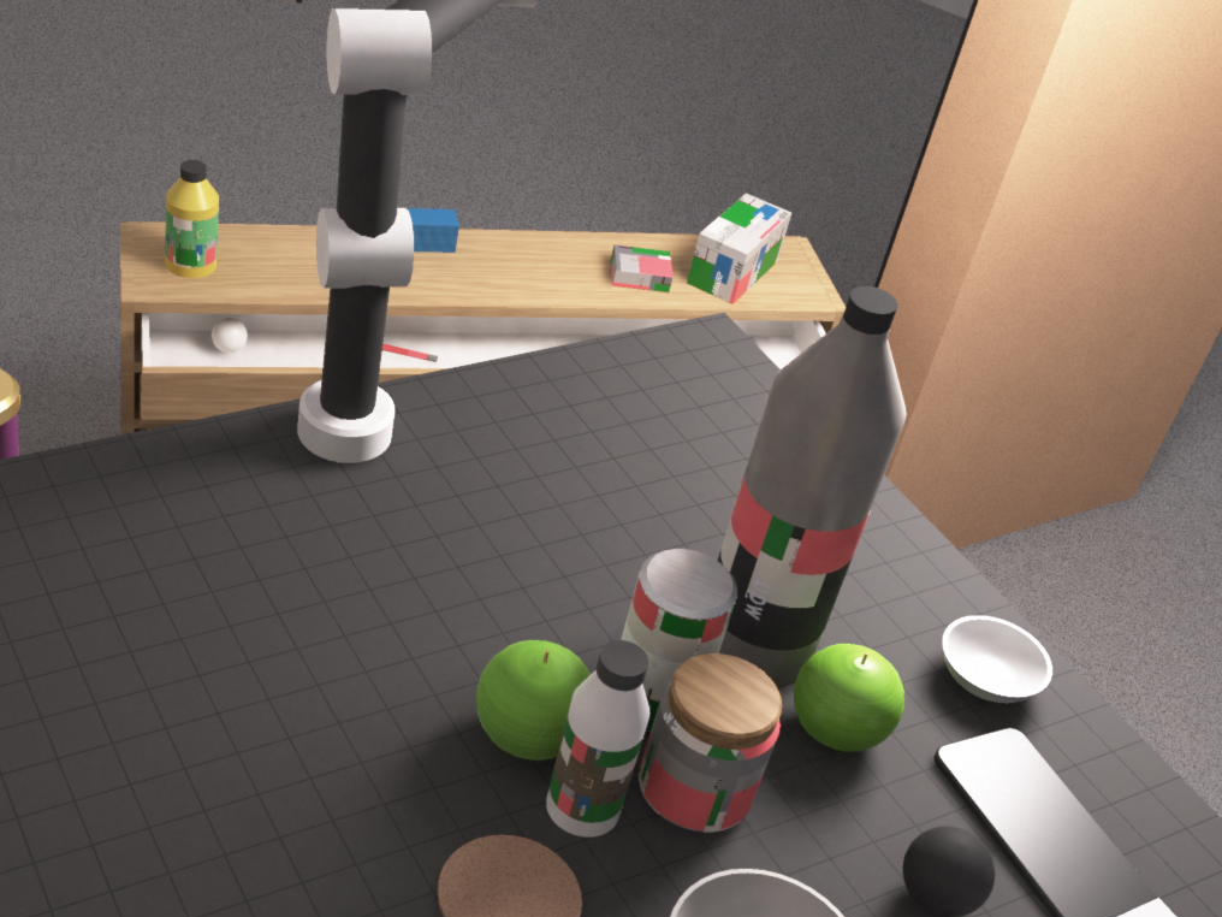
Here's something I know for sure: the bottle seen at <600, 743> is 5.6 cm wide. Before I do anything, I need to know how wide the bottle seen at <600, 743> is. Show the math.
True span = 5.6 cm, as given
So the width is 5.6 cm.
